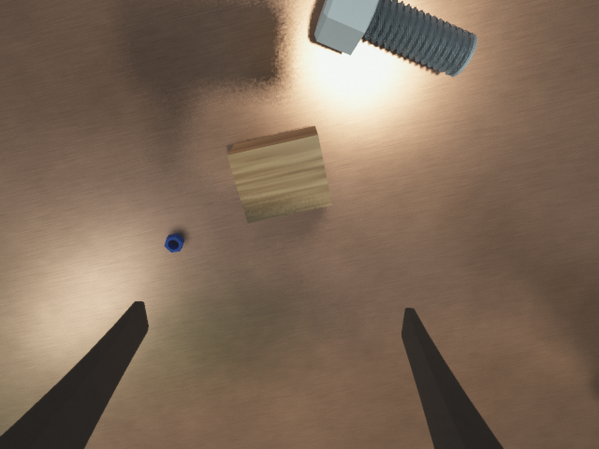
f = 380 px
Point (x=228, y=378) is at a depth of 27.3 centimeters.
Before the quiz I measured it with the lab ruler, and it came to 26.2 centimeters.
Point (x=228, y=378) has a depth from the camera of 26.2 centimeters.
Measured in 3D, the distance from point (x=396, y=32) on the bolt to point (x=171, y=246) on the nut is 15.8 centimeters.
